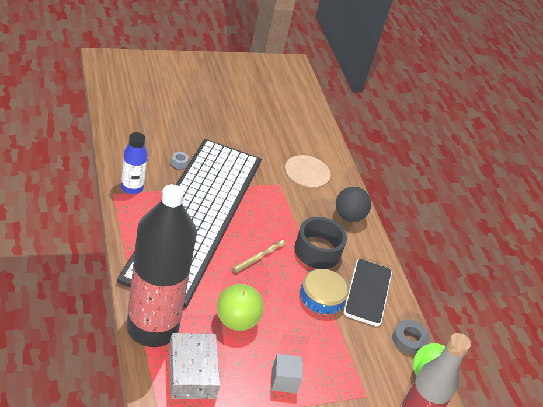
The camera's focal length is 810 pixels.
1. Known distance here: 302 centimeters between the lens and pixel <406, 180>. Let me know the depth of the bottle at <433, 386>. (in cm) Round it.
Roughly 120 centimeters.
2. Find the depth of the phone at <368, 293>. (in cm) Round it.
Roughly 150 centimeters.
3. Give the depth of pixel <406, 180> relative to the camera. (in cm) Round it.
302 centimeters.
